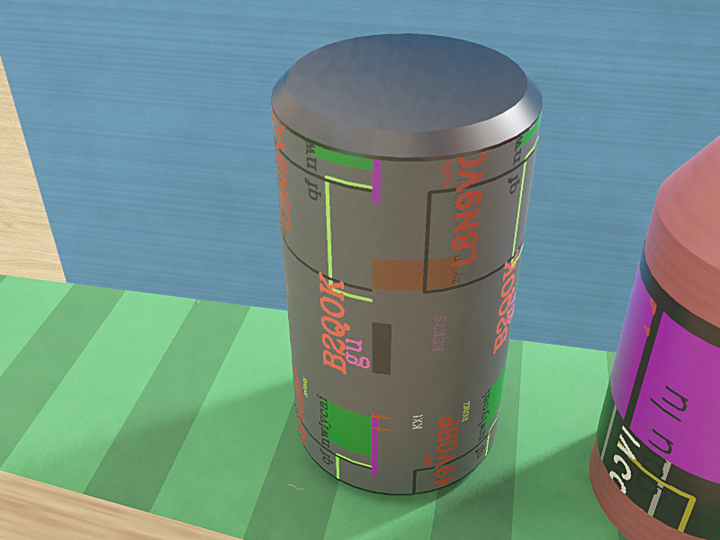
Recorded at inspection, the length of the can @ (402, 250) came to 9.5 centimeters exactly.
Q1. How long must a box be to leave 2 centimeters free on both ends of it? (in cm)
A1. 13.5 centimeters

